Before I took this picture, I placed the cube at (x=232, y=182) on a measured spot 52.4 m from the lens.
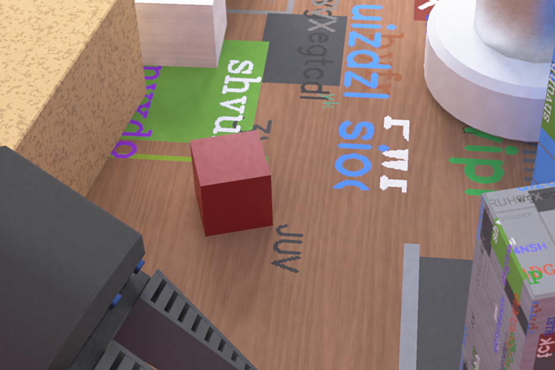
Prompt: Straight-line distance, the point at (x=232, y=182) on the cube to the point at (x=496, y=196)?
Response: 23.1 cm

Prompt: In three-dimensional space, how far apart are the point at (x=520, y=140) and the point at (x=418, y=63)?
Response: 8.2 cm

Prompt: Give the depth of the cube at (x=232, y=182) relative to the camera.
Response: Roughly 52.4 cm. The 52.4 m figure must have the wrong number or unit.

